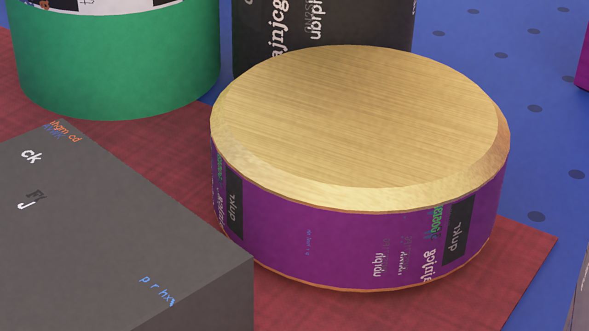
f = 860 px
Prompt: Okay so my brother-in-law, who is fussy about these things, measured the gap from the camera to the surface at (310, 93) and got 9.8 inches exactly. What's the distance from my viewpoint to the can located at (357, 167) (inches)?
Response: 8.6 inches.

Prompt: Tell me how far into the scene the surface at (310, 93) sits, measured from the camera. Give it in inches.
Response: 9.8 inches.

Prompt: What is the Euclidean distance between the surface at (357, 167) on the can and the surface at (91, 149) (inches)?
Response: 2.9 inches.

